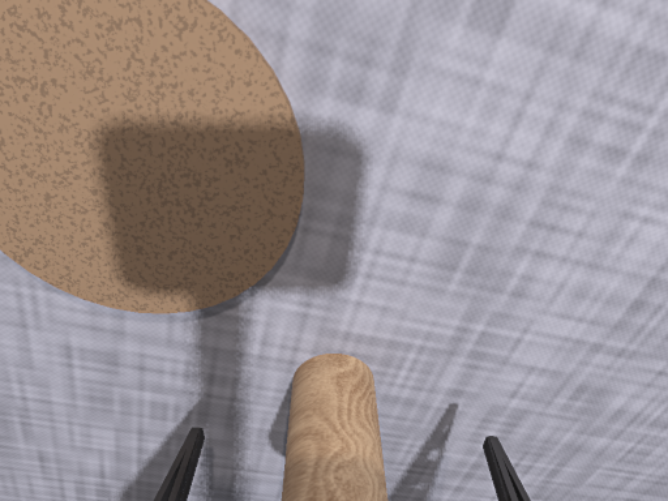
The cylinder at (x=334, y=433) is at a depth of 11.2 cm.
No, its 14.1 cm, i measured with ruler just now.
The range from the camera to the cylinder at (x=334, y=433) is 14.1 cm.
